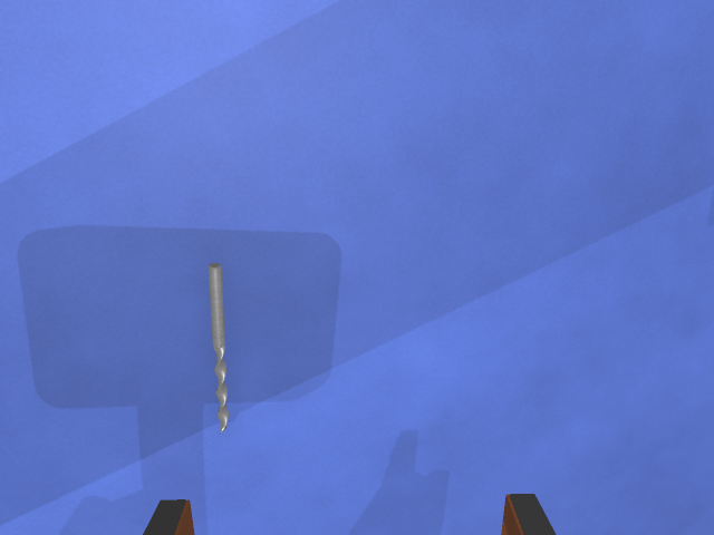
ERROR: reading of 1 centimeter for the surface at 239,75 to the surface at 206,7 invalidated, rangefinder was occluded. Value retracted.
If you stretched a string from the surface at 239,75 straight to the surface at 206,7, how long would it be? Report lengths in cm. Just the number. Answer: 1.6
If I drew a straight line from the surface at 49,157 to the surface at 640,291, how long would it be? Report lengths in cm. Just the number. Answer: 19.4
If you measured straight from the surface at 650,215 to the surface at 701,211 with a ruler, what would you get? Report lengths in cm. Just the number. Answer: 2
